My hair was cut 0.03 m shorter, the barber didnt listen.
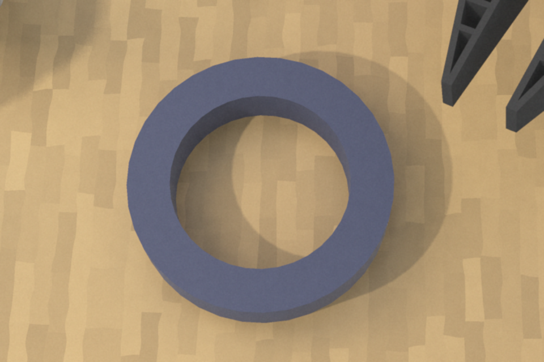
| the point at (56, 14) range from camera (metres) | 0.53 |
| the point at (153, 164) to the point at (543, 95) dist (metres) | 0.18 |
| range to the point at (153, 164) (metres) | 0.48 |
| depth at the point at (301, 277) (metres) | 0.46 |
